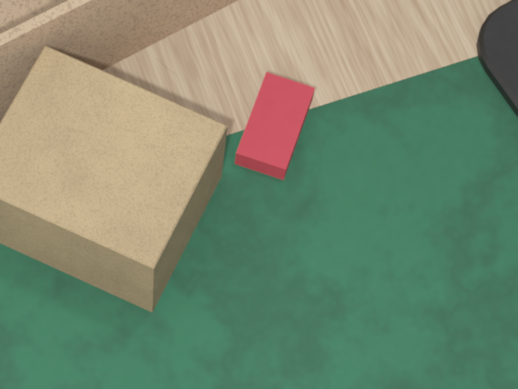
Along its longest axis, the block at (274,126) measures 0.05 metres.
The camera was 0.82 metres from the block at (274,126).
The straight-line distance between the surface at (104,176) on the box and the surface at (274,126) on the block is 0.11 metres.
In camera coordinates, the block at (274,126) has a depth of 0.82 metres.
